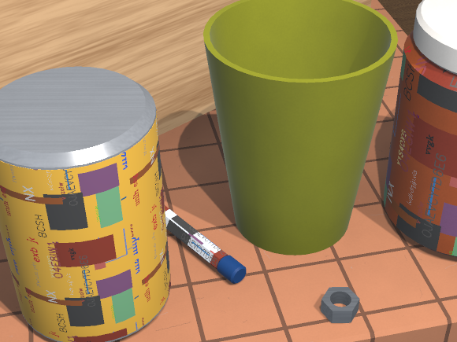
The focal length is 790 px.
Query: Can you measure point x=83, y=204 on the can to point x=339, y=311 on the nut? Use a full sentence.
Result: In the real scene, point x=83, y=204 on the can and point x=339, y=311 on the nut are separated by 13.5 cm, point to point.
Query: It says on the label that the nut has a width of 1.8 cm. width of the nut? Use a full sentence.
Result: Measured across, the nut comes to 1.8 cm.
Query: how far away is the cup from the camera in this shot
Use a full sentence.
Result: Seen from the camera, the cup lies at a depth of 35 cm.
